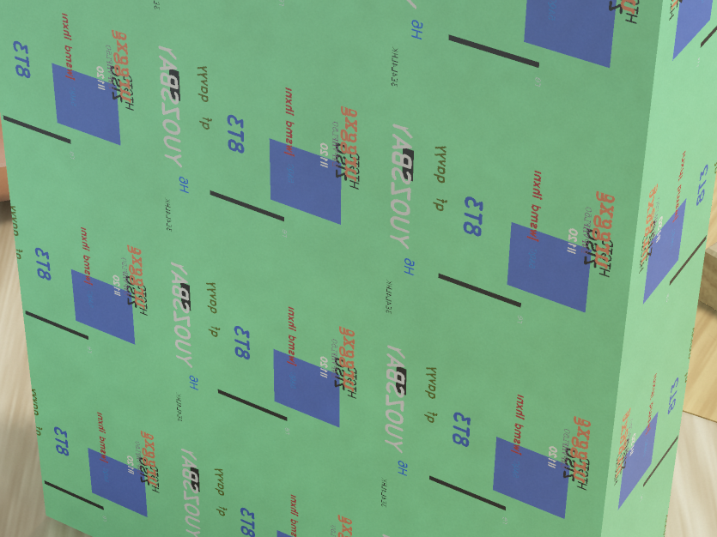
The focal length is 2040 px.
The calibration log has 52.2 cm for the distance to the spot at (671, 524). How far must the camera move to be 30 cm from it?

22.2 cm

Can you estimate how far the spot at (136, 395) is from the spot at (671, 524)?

14.4 cm

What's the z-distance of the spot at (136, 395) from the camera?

47.6 cm

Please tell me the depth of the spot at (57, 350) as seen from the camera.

48.2 cm

